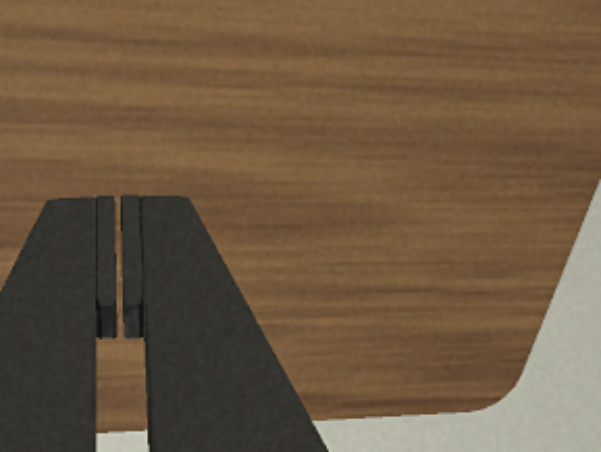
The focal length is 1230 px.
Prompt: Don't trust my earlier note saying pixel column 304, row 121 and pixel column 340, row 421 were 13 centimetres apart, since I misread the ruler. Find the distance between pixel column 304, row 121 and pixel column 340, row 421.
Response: Approximately 12 centimetres

